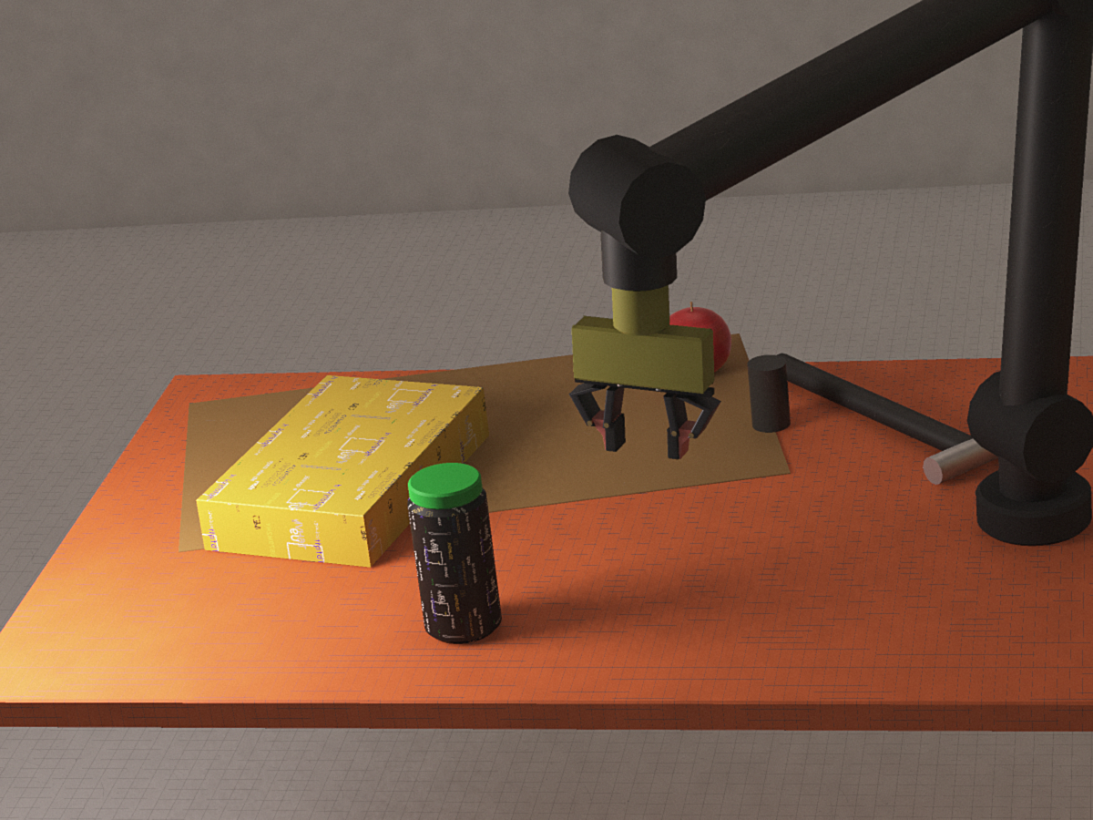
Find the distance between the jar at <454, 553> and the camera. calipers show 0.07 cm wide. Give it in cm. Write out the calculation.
0.07 cm can't be right, so I'll go by the picture.
Actual size ≈ 6.8 cm
Opposite edges: (415, 558), (493, 548)
Size in the image = √((493 − 415)² + (558 − 548)²) = 79 px
Focal length ≈ 2890 px
Distance = focal length × actual size / size in the image = 2890 × 6.8 / 79 = 248.8 cm
